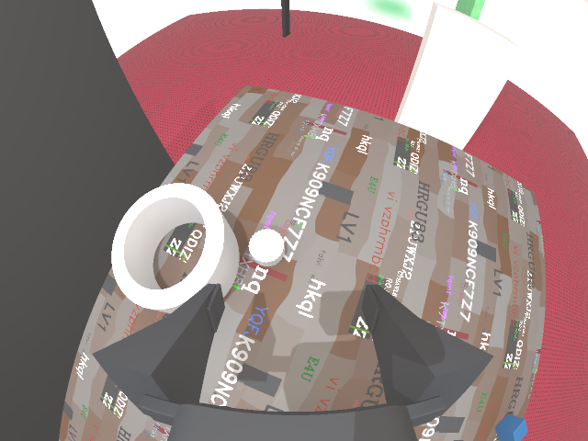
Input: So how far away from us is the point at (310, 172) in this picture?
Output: 242 millimetres
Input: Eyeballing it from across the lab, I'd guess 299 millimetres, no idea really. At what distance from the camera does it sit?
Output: 242 millimetres
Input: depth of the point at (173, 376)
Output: 61 millimetres
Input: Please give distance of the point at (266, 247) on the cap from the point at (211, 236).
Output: 50 millimetres
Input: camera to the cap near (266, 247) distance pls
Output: 192 millimetres
